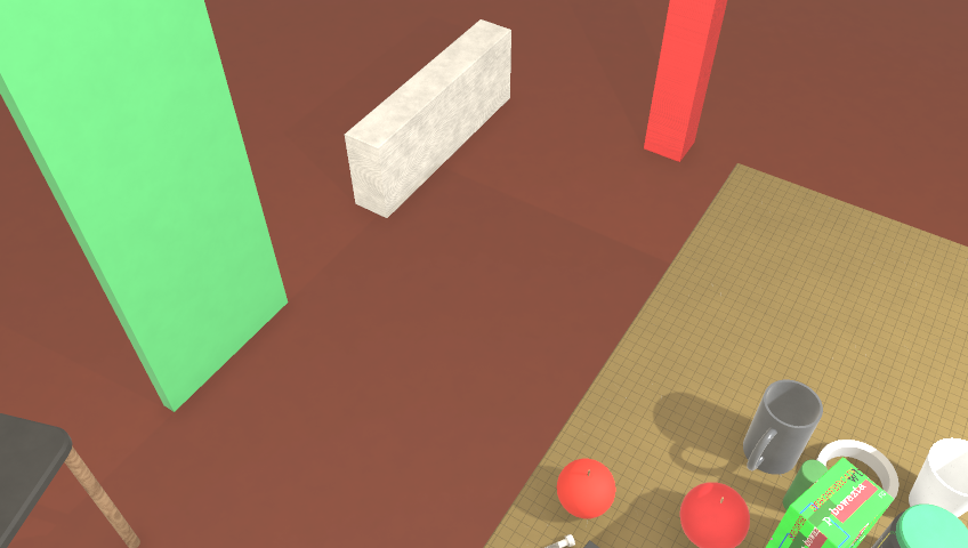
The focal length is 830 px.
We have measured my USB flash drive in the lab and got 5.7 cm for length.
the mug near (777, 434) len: 12.1 cm
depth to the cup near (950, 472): 101.3 cm
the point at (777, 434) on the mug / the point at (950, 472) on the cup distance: 22.3 cm
